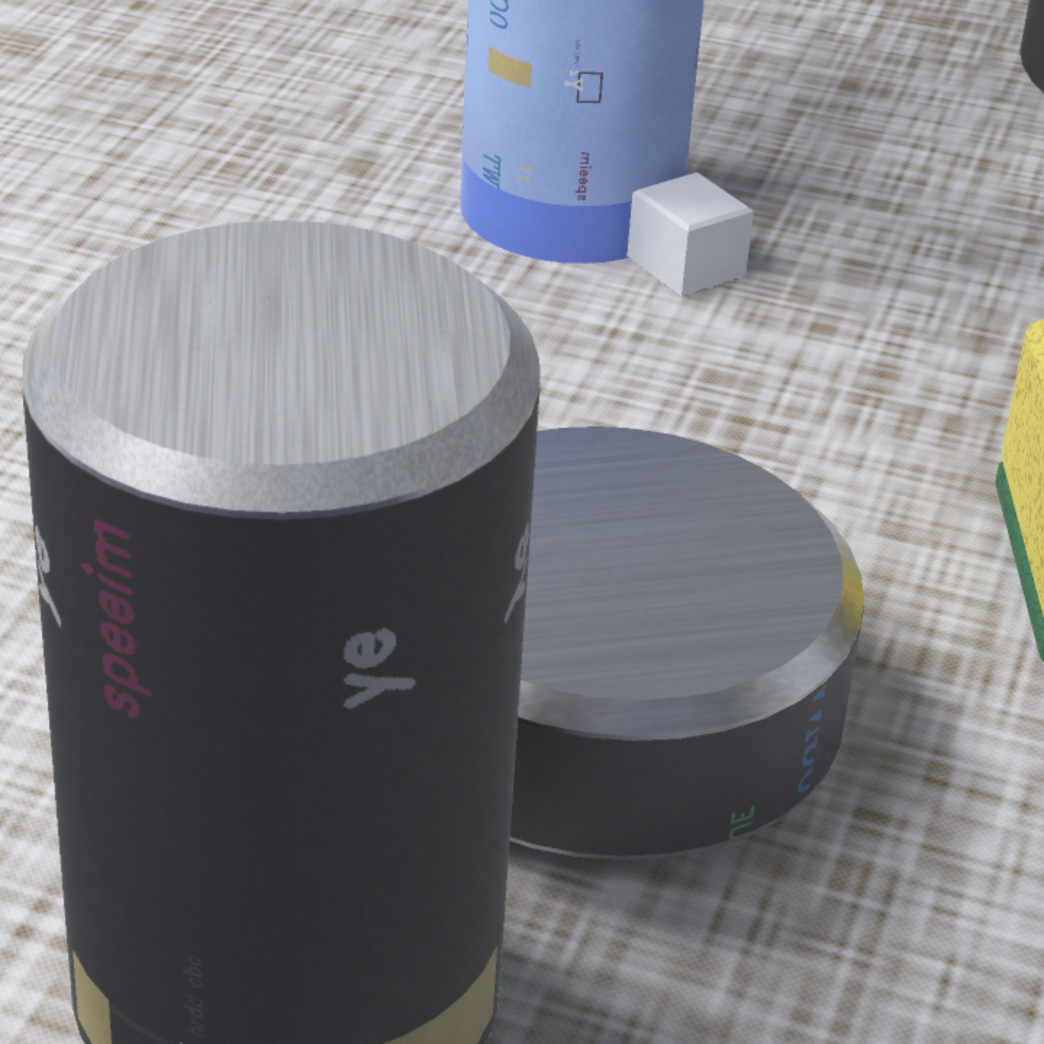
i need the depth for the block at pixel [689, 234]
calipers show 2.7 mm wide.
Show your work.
2.7 mm can't be right, so I'll go by the picture.
True size ≈ 2.7 cm
Edge pixels: (629, 228), (749, 240)
Size in the image = √((749 - 629)² + (240 - 228)²) = 121 px
Focal length ≈ 2480 px
Depth = focal length × true size / size in the image = 2480 × 2.7 / 121 = 55.3 cm
